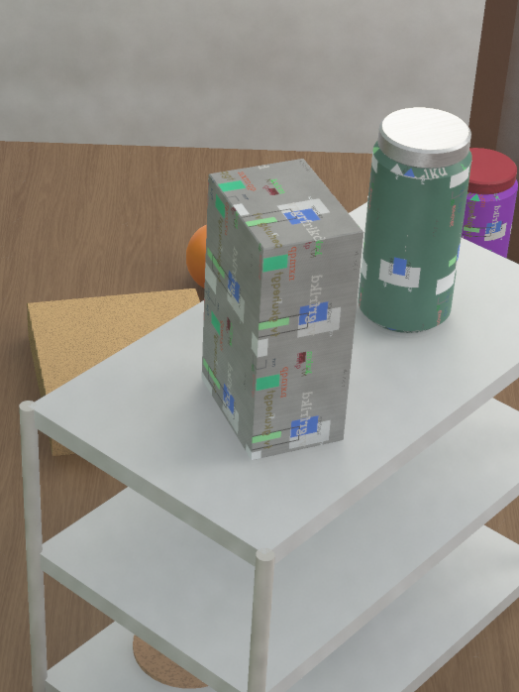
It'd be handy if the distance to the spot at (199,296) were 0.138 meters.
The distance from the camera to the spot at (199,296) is 1.793 meters.
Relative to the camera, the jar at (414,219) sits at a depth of 1.202 meters.
